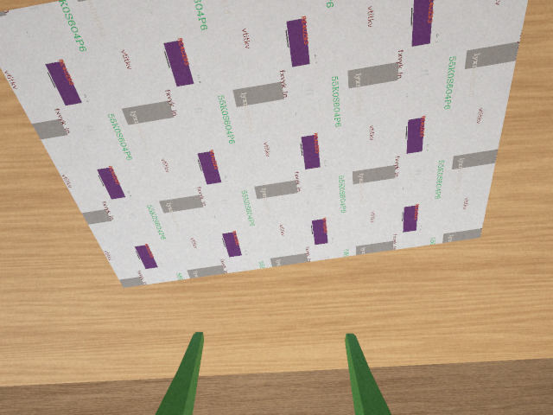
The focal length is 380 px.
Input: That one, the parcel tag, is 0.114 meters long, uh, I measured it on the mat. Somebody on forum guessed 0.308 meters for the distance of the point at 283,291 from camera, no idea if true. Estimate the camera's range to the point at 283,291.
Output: Approx. 0.333 meters
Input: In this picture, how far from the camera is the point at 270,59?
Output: Approx. 0.22 meters
